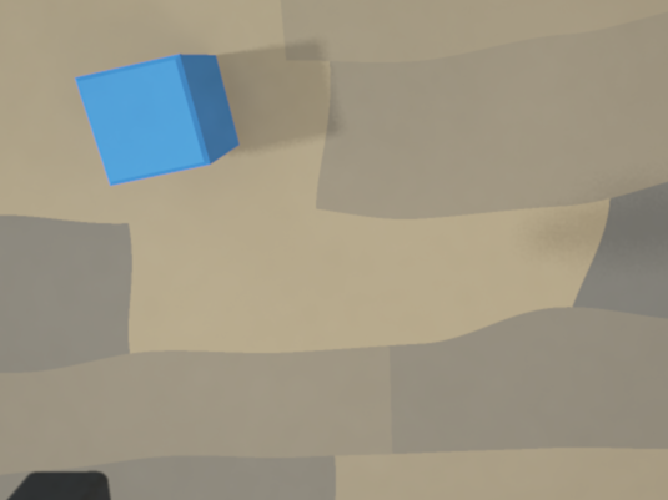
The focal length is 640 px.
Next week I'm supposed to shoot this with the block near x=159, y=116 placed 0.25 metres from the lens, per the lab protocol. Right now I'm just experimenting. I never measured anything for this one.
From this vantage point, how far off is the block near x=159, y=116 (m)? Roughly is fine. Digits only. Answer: 0.18
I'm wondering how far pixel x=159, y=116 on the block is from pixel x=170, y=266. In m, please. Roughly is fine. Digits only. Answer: 0.08
